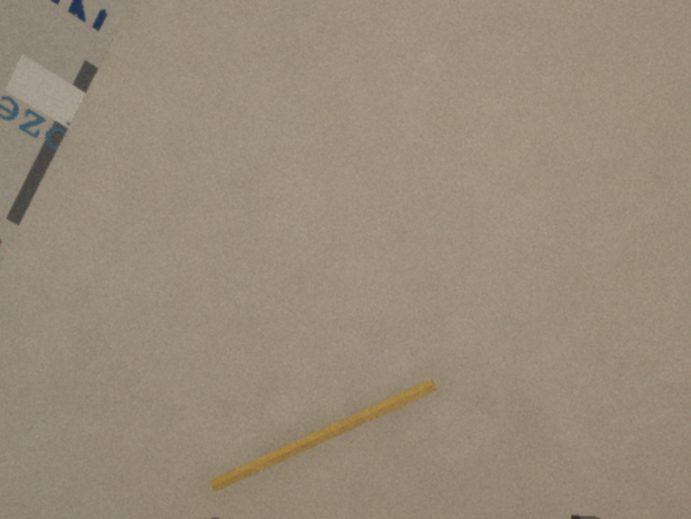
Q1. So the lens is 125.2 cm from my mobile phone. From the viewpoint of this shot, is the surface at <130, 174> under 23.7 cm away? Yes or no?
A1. Yes

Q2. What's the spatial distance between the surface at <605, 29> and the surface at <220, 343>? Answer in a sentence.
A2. Taking depth into account, the surface at <605, 29> and the surface at <220, 343> are 12.9 cm apart.

